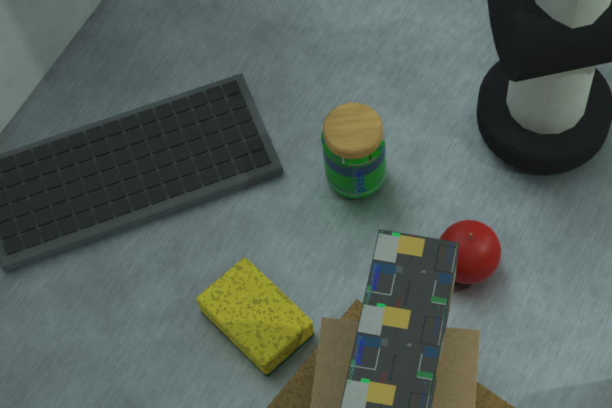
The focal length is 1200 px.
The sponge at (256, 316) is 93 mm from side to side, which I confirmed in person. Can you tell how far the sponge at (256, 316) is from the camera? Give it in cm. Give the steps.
Actual size ≈ 9.3 cm (from the question)
Opposite edges: (230, 341), (280, 291)
Size in pixels = √((280 − 230)² + (341 − 291)²) = 71 px
Depth = focal length × actual size ÷ size in pixels = 1200 × 9.3 ÷ 71 = 157.2 cm
